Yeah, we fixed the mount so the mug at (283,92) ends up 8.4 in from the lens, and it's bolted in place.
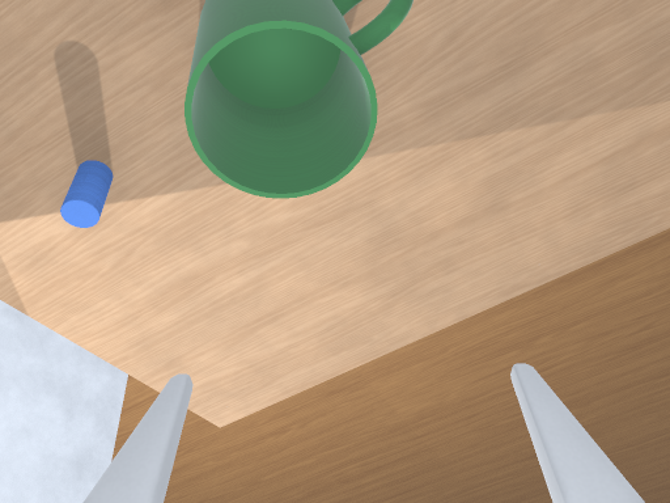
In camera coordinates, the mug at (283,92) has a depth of 8.4 in.
